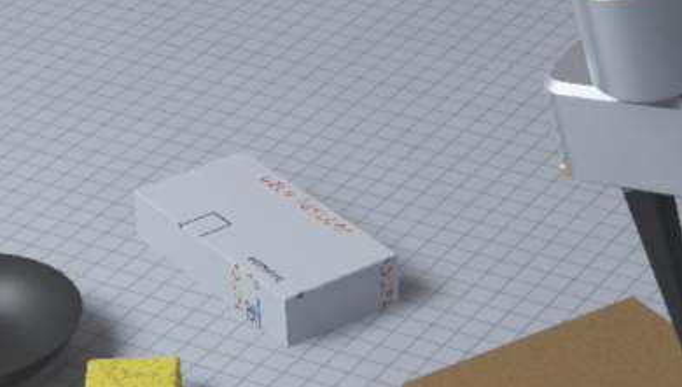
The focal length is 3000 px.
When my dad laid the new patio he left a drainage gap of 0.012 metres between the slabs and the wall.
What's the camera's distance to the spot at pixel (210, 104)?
It's roughly 2.2 metres from the lens.
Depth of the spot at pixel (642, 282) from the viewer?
I'd estimate 2 metres.
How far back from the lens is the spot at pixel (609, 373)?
Around 1.8 metres.
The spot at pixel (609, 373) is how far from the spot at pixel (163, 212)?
About 0.4 metres.
